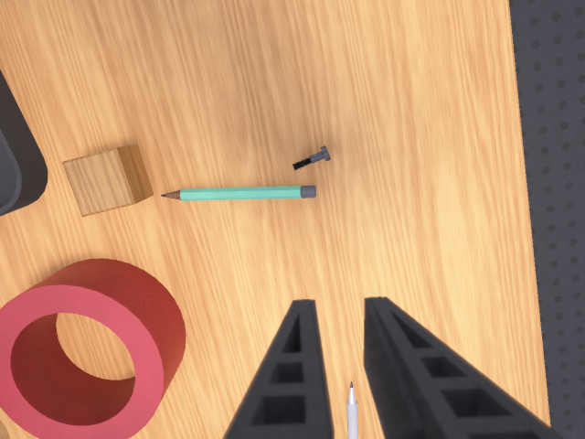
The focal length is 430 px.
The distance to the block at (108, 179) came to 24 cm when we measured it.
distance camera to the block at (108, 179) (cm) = 24
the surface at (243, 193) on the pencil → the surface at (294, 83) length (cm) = 7.3
